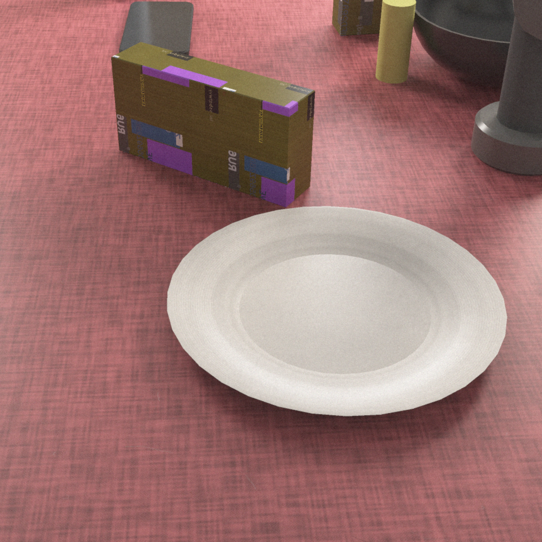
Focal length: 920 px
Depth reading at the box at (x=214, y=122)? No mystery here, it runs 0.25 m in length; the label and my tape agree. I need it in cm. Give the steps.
Actual size ~ 25.0 cm (as stated)
Edge pixels: (114, 97), (311, 152)
Size in the image = sqrt((311 - 114)**2 + (152 - 97)**2) = 205 px
Distance = focal length * actual size / size in the image = 920 * 25.0 / 205 = 112.2 cm
